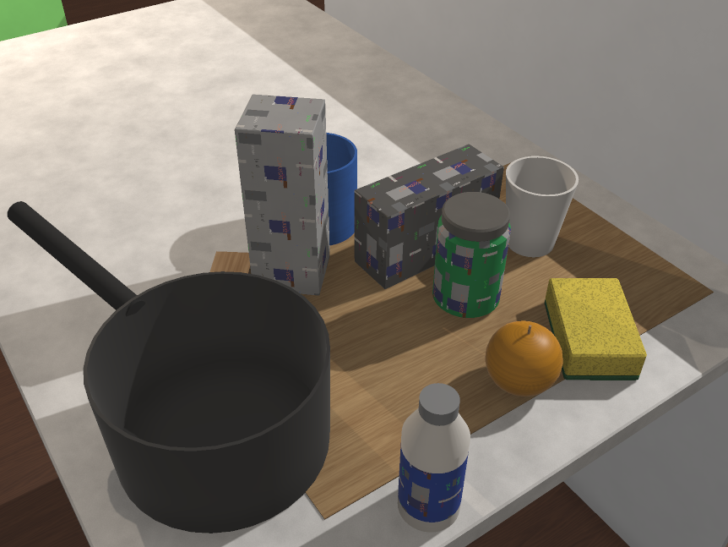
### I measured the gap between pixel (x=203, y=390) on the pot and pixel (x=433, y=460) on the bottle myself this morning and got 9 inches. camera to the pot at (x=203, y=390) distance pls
Depth: 25.4 inches.

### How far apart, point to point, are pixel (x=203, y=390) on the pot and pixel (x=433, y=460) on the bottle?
Using the given value, 9 inches.

